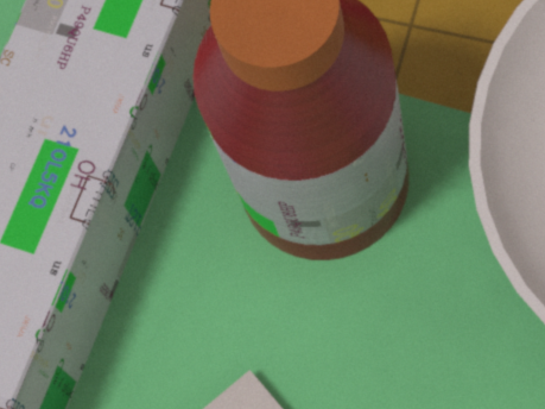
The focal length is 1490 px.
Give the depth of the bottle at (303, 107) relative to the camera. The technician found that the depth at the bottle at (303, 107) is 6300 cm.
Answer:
It looks closer to 35.6 cm, so I'd double-check that 6300 cm.
